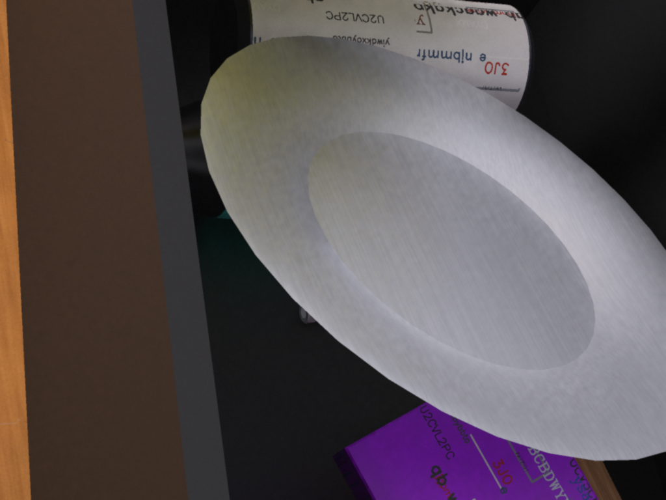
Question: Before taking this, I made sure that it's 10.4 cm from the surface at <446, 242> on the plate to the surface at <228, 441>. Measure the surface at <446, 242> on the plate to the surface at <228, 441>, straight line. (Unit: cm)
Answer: 10.4

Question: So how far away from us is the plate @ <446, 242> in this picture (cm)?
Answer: 37.1

